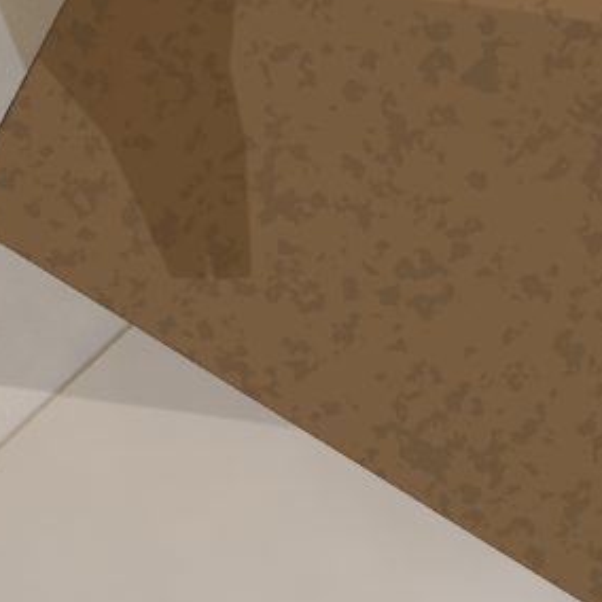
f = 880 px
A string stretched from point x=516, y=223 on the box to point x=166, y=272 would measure 5.4 centimetres.
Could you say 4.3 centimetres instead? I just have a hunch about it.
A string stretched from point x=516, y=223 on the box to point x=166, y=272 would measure 5.4 centimetres.
